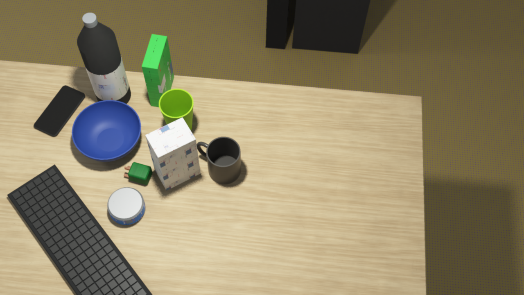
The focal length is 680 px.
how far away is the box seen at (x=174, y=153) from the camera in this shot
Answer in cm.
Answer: 151 cm.
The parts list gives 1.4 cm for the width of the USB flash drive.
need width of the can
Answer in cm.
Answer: 8 cm.
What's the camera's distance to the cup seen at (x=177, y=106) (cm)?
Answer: 170 cm.
